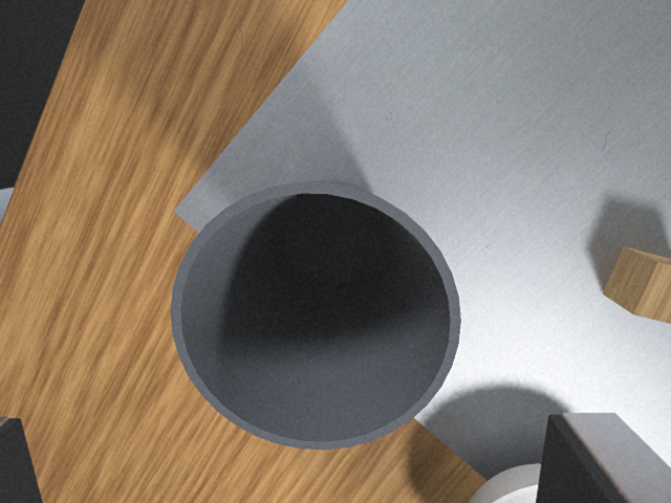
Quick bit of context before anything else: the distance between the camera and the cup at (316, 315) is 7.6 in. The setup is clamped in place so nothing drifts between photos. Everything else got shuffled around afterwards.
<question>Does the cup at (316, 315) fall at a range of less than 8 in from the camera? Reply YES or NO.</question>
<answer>YES.</answer>
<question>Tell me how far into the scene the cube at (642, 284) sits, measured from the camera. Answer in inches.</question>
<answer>7.8 in.</answer>
